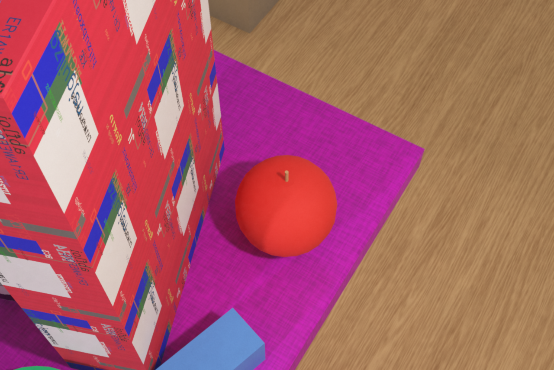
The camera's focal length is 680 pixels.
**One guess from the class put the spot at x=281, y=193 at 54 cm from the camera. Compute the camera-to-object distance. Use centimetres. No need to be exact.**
46 cm

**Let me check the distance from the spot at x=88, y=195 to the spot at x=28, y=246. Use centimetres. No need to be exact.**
4 cm

